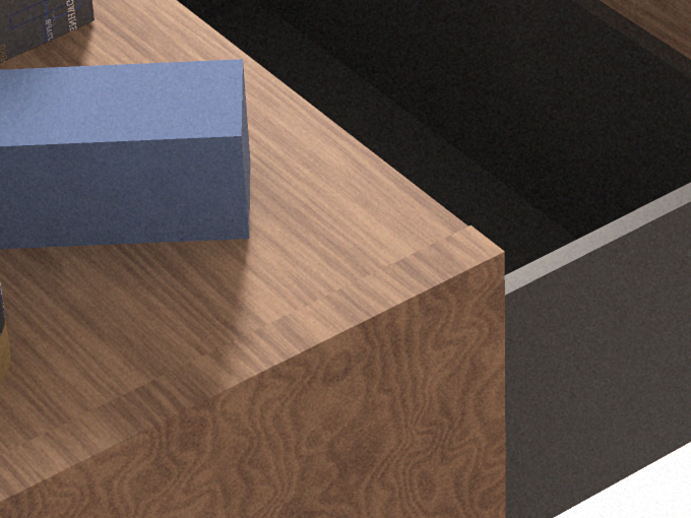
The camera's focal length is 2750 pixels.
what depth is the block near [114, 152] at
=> Roughly 0.839 metres.
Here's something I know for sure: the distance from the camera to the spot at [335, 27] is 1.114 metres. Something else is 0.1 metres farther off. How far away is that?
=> It works out to 1.214 metres.
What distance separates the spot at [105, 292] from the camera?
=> That's 0.78 metres.
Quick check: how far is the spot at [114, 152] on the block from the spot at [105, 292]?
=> 0.04 metres
